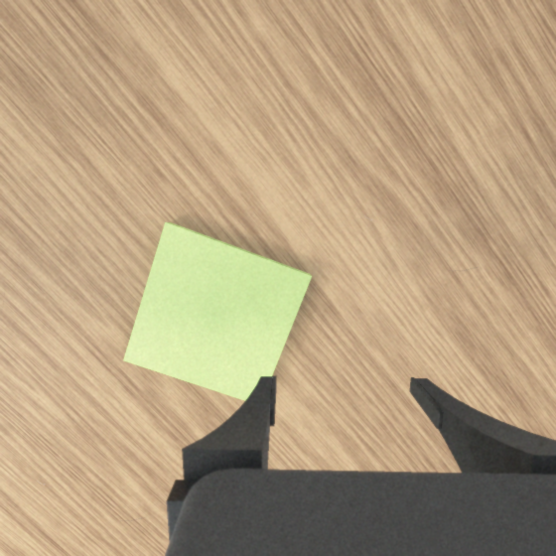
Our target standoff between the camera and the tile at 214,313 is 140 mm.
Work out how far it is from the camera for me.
About 167 mm.

